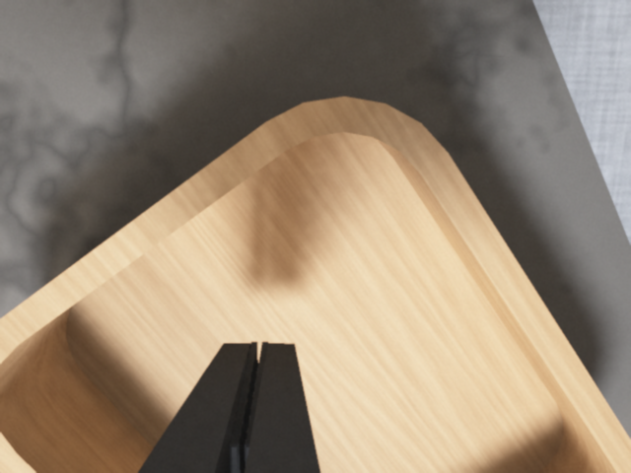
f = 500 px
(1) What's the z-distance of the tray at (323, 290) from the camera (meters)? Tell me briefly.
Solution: The tray at (323, 290) sits about 0.144 meters away.
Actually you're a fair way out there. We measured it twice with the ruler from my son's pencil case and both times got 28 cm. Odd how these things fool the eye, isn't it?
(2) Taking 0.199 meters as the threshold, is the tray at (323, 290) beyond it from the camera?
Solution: Yes.
